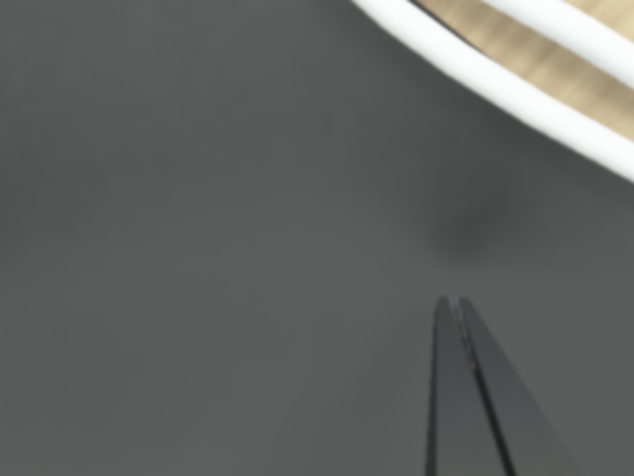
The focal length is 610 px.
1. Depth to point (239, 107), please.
about 14.4 centimeters
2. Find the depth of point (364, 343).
about 17.6 centimeters
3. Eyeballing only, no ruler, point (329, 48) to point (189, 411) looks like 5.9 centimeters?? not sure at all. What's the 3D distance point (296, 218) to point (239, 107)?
about 3.2 centimeters
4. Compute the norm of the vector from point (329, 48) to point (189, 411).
about 13.3 centimeters
